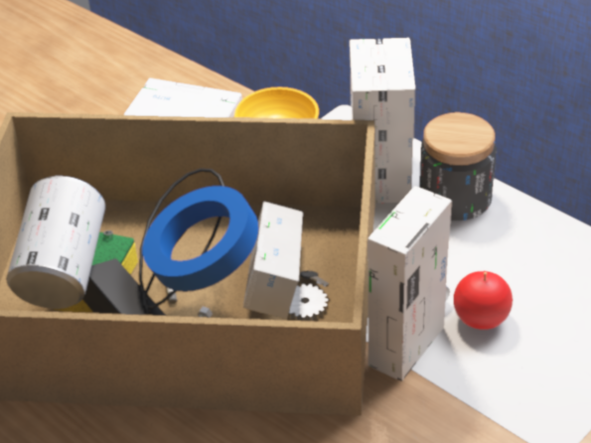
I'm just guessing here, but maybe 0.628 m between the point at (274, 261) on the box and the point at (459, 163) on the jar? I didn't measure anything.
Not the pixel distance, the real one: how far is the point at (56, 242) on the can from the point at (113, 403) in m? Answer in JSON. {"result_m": 0.166}
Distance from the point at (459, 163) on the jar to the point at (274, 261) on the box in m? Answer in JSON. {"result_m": 0.249}
